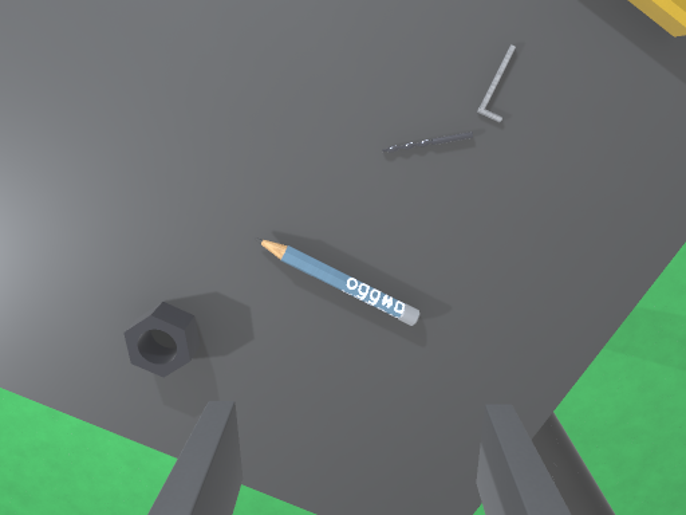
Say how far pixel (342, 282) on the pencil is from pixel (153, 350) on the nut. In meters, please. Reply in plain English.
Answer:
Around 0.134 metres, point to point.
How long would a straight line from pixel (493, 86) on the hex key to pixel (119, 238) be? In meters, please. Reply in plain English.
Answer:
Looks like 0.238 metres.
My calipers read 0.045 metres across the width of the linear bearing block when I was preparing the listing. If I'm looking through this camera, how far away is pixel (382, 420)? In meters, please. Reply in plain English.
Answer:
0.34 metres.
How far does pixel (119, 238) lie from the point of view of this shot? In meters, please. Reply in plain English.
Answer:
0.301 metres or so.
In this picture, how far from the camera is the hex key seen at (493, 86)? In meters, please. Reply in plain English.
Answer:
I'd say 0.262 metres.
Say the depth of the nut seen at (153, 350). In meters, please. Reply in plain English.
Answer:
Looks like 0.316 metres.
